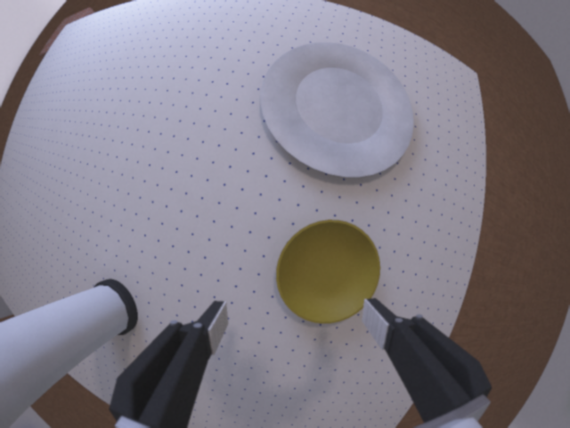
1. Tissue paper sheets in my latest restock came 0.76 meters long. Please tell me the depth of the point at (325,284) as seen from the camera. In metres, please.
0.265 meters
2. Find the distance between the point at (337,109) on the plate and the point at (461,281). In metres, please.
0.339 meters
